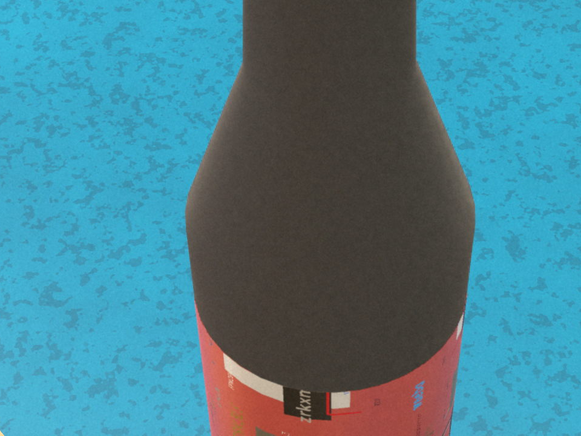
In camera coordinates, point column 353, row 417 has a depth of 27.4 cm.
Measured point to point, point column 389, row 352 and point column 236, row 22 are 28.9 cm apart.
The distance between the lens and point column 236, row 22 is 52.6 cm.
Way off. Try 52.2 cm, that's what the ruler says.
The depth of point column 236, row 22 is 52.2 cm.
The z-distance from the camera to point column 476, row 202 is 45.3 cm.
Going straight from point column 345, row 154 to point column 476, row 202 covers 22.9 cm.
